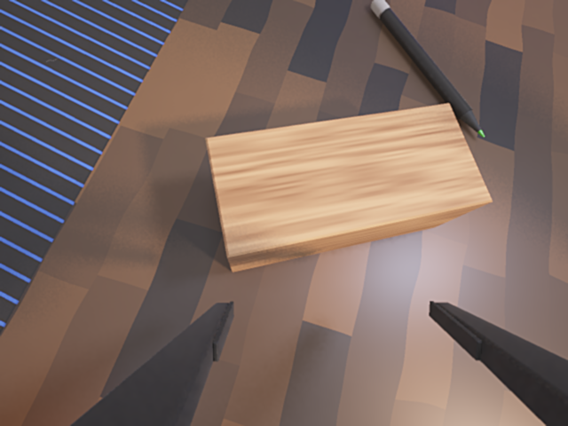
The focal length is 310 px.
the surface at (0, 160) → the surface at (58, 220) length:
4.8 cm
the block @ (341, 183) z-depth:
13 cm
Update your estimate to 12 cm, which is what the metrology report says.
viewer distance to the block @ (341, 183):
12 cm
